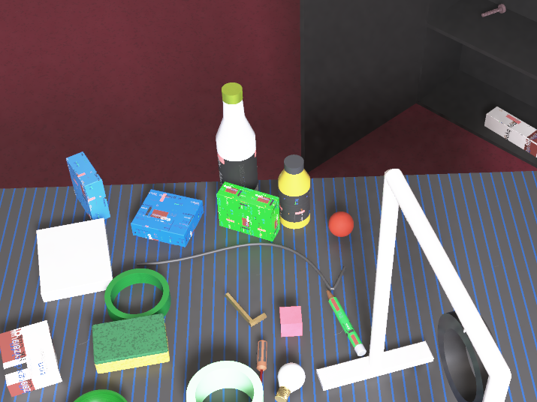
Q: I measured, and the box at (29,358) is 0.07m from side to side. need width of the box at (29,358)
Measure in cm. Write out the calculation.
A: True span = 7.0 cm (as stated)
Answer: 7.0 cm
